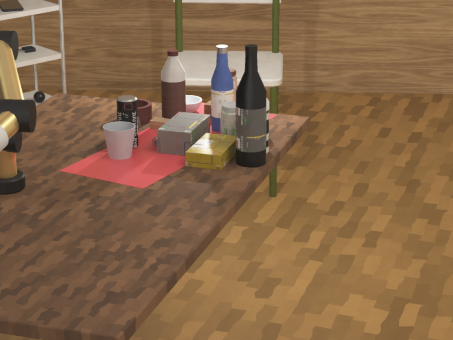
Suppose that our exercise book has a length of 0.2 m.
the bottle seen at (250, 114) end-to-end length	0.31 m
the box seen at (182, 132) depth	3.12 m
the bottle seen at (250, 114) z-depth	3.01 m
